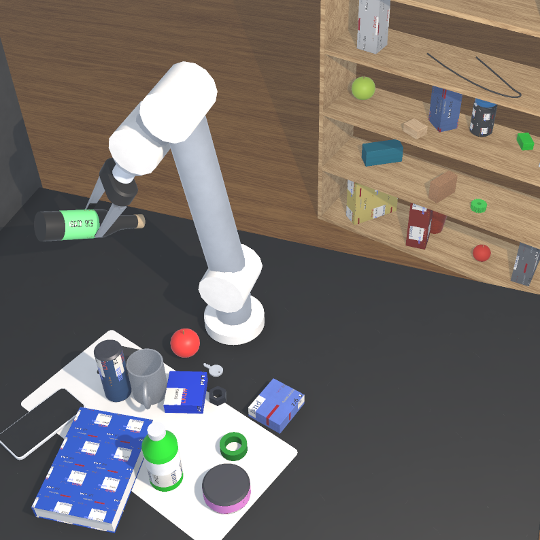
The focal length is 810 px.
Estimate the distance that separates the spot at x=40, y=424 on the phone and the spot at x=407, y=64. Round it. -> 5 feet
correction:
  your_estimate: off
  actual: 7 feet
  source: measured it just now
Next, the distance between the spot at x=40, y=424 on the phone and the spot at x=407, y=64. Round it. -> 7 feet
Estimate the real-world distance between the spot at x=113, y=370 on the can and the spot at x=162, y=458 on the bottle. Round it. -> 1 foot
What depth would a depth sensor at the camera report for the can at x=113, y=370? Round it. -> 7 feet
